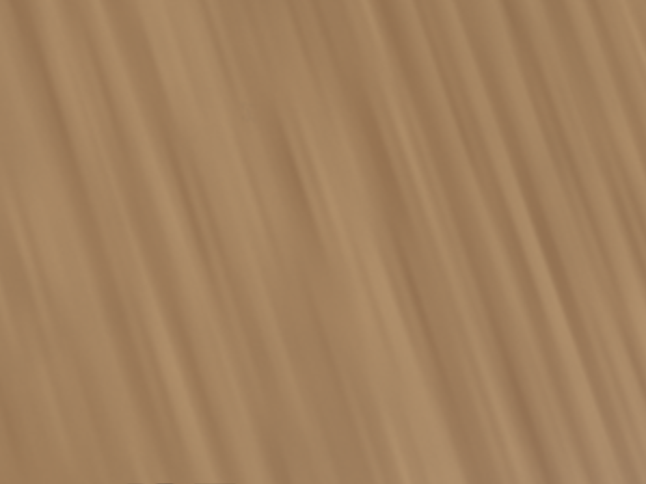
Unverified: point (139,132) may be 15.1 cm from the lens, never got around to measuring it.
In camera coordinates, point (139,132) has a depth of 18.4 cm.
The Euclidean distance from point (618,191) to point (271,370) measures 7.6 cm.
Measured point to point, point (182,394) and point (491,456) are 5.7 cm apart.
